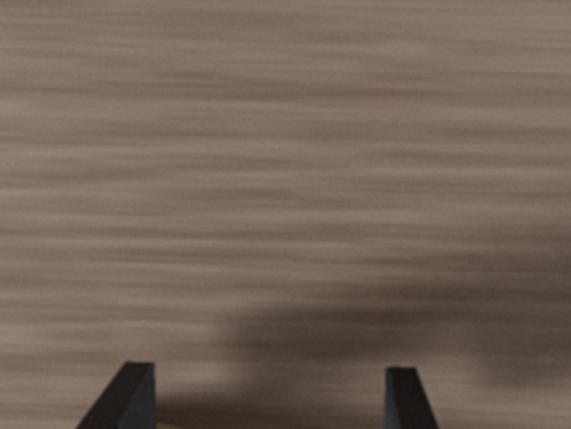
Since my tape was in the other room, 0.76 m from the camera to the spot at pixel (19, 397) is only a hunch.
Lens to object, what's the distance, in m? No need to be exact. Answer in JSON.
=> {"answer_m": 0.16}
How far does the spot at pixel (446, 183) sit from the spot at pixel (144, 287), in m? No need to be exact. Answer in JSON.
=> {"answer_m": 0.07}
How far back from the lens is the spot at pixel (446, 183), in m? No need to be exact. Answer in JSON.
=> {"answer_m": 0.14}
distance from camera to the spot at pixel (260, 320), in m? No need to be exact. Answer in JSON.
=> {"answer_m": 0.15}
